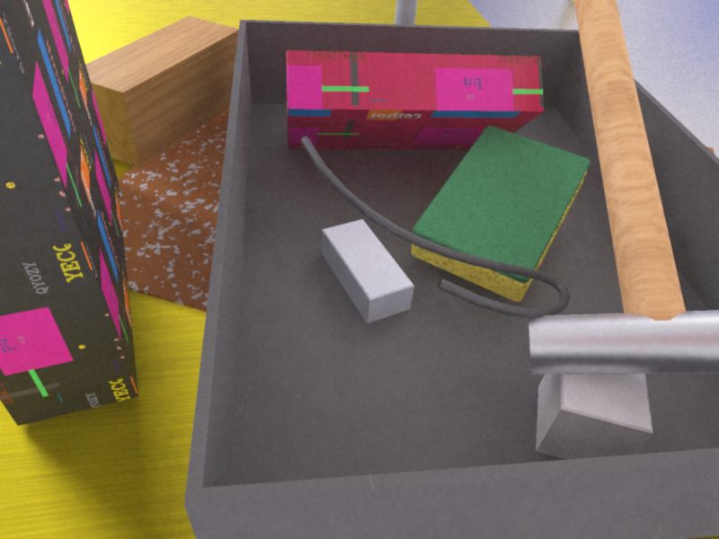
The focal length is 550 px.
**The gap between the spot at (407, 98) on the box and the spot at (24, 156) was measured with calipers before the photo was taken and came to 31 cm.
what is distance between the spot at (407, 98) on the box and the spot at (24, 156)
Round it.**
31 cm

